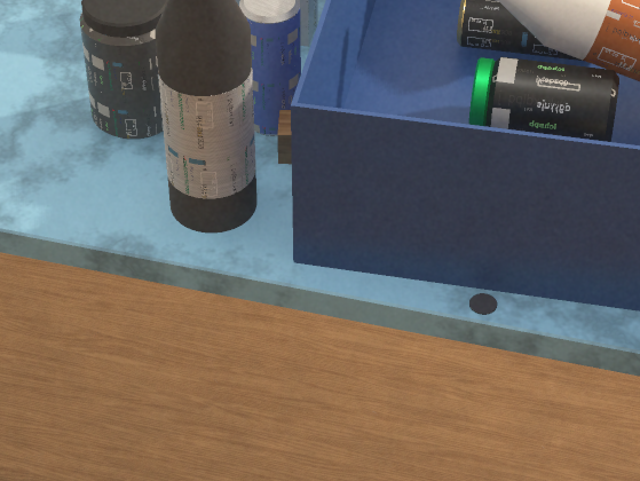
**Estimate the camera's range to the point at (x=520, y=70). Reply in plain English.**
Depth: 1.43 metres.

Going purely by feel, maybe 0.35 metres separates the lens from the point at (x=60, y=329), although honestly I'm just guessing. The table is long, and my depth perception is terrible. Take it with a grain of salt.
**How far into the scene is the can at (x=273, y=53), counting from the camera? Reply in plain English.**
The camera is 1.42 metres from the can at (x=273, y=53).

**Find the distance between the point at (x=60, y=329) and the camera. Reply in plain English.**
Approximately 2.61 metres.

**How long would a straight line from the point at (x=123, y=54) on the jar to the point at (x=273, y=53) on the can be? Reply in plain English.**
0.13 metres or so.

